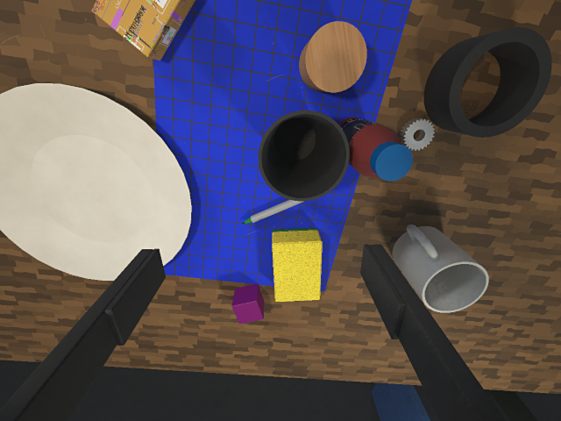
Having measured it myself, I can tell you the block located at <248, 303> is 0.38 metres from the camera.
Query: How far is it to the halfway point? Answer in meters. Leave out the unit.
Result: 0.19
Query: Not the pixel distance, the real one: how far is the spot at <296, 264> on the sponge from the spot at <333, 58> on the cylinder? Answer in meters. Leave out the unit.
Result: 0.243
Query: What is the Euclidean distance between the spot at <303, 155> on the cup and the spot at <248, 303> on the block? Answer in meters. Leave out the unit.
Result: 0.226
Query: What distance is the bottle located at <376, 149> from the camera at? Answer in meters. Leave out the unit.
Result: 0.212
